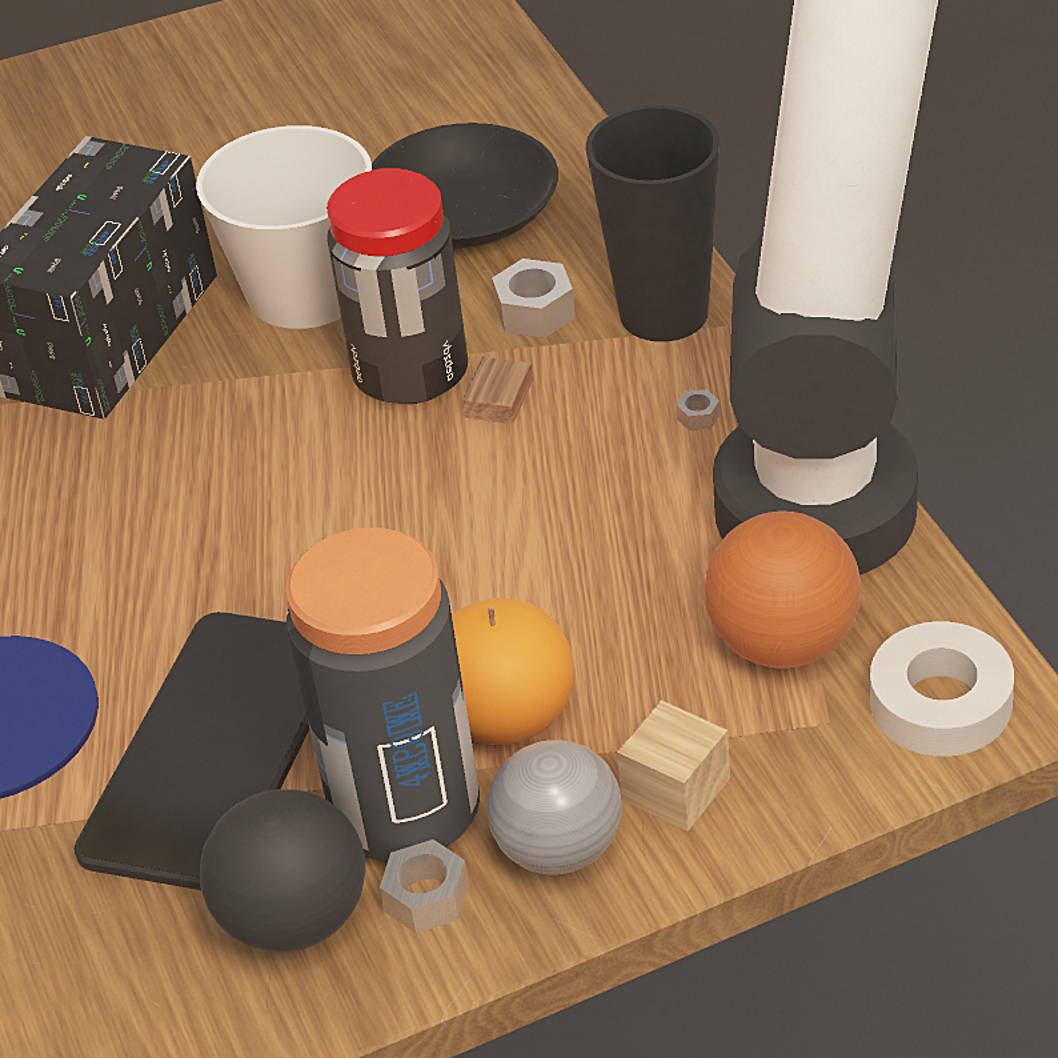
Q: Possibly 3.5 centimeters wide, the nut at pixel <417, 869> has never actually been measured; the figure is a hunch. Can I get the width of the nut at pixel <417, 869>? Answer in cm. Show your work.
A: Depth ≈ 105.5 cm
Opposite edges: (383, 899), (467, 873)
Apparent size = sqrt((467 - 383)^2 + (899 - 873)^2) = 88 px
Focal length ≈ 2530 px
Real size = depth * apparent size / focal length = 105.5 * 88 / 2530 = 3.7 cm
